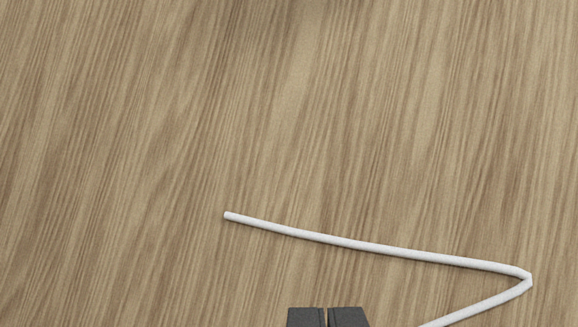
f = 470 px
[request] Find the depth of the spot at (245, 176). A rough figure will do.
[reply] 32 centimetres
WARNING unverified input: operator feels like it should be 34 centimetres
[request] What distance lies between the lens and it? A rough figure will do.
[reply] 32 centimetres
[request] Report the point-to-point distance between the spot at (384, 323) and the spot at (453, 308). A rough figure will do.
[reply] 4 centimetres
